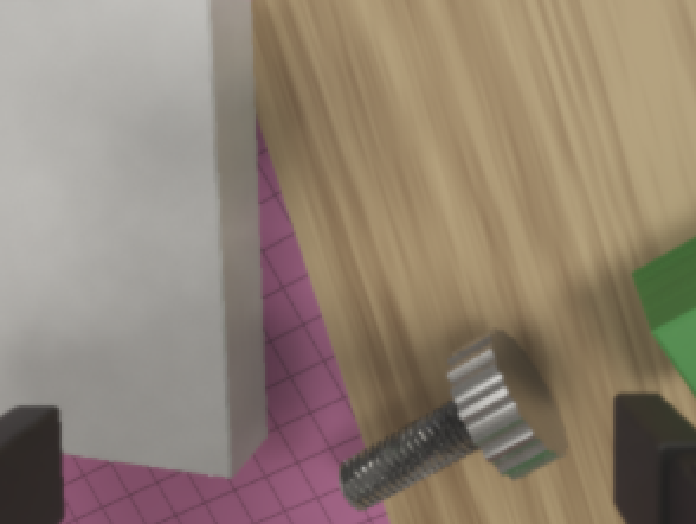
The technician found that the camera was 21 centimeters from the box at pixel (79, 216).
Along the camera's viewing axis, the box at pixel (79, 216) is 21 centimeters out.
